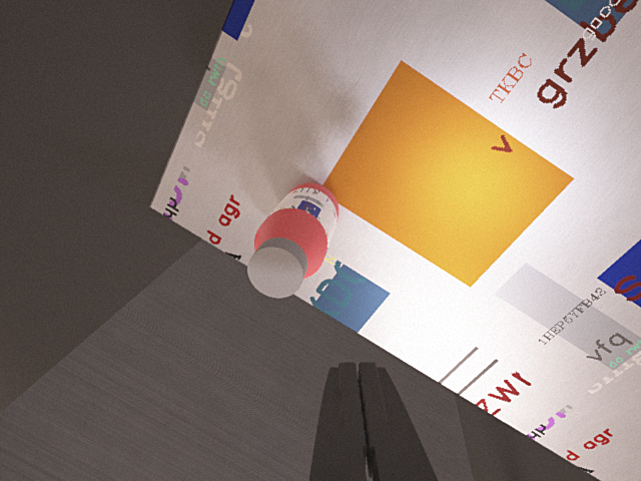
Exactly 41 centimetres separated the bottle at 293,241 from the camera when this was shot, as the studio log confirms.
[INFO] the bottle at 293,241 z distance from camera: 41 centimetres.
